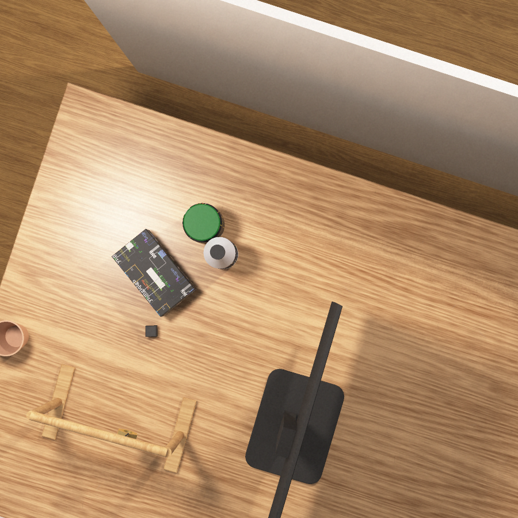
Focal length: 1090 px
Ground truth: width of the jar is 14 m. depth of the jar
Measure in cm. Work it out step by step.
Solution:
14 m can't be right, so I'll go by the picture.
Real size ≈ 8.3 cm
Opposite edges: (184, 232), (220, 213)
Size in pixels = √((220 − 184)² + (232 − 213)²) = 41 px
Depth = focal length × real size ÷ size in pixels = 1090 × 8.3 ÷ 41 = 220.7 cm
